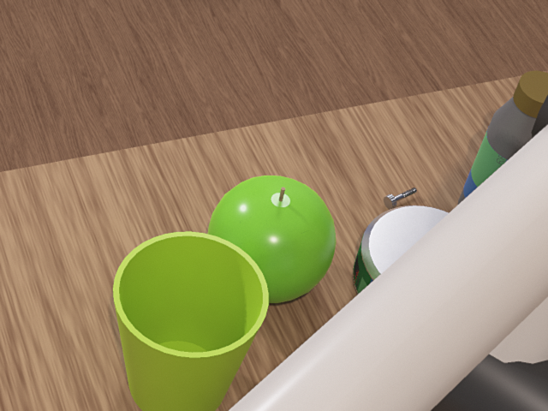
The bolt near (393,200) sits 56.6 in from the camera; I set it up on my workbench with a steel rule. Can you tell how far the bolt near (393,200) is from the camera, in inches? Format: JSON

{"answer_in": 56.6}

